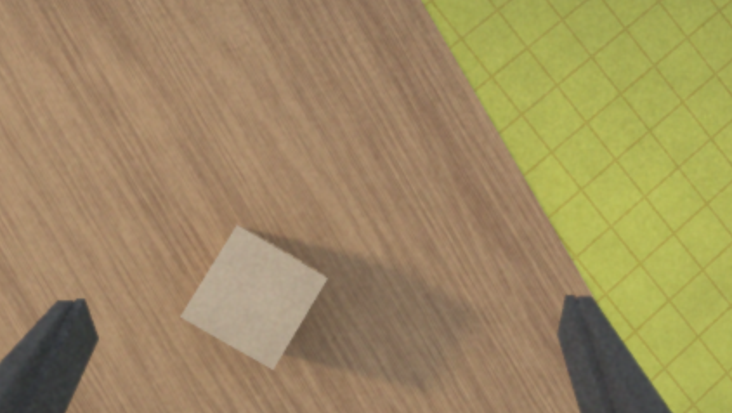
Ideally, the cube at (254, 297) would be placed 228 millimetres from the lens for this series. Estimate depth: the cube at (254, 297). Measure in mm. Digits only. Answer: 202
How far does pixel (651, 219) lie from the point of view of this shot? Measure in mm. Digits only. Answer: 249
